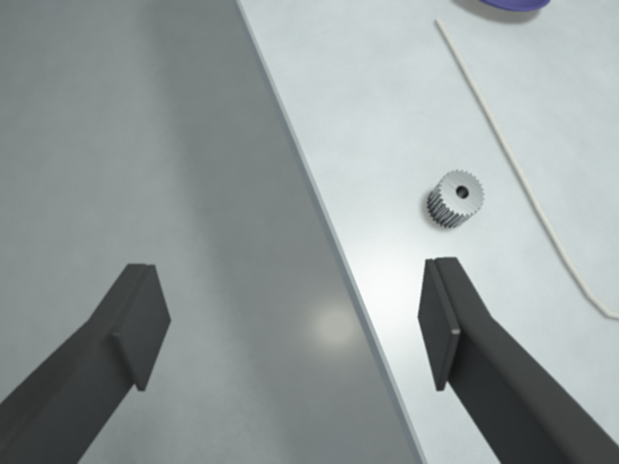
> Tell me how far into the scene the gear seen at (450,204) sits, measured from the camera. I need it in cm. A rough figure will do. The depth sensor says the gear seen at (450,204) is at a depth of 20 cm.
20 cm
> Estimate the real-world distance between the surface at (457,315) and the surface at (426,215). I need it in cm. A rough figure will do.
14 cm
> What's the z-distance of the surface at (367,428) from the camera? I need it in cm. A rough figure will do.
77 cm
